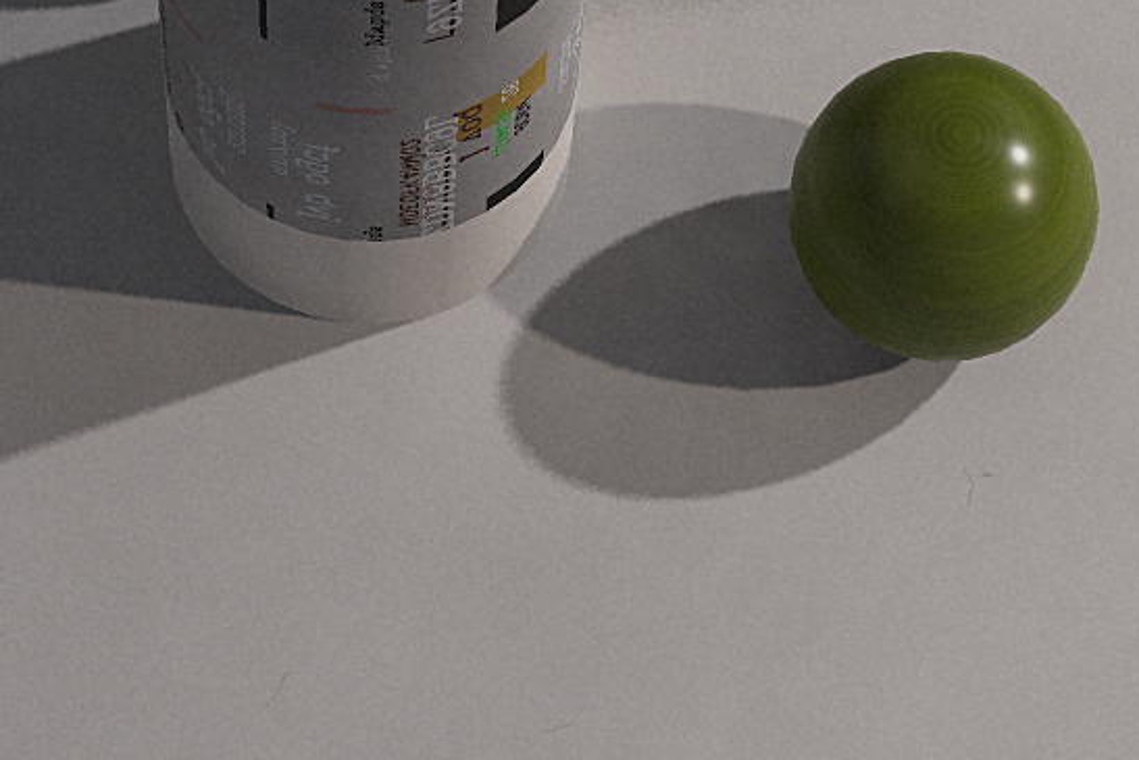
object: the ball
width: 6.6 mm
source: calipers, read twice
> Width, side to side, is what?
That 6.6 mm doesn't fit this picture. I'd estimate 6.6 centimeters.
